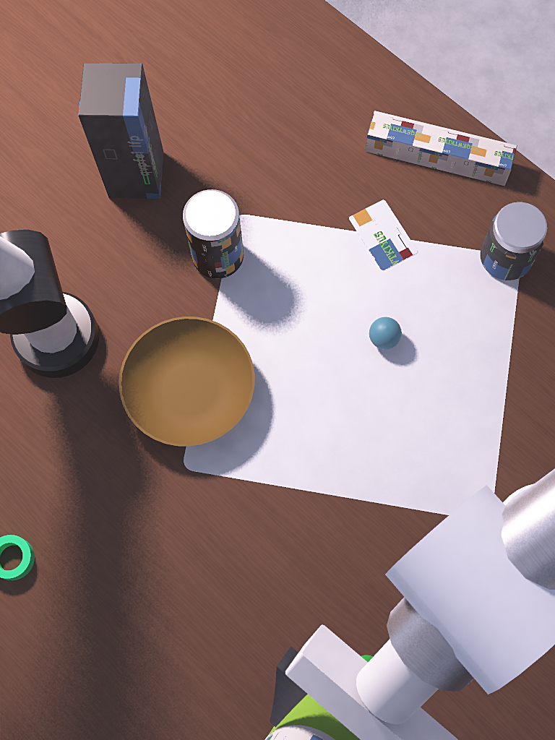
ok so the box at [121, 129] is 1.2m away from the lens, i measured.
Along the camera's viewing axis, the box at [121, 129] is 1.2m out.
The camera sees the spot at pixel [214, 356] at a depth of 1.29m.
